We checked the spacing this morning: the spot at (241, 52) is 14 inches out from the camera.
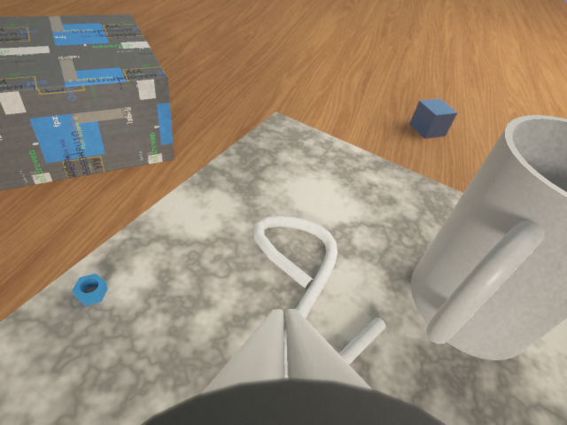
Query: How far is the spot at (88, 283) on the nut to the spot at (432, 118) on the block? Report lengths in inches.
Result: ~9.8 inches.
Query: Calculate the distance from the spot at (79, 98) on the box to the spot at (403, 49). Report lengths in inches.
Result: ~14 inches.
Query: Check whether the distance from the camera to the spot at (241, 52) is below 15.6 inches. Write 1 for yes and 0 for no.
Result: 1
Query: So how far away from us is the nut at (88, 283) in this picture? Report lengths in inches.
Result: ~6.4 inches.
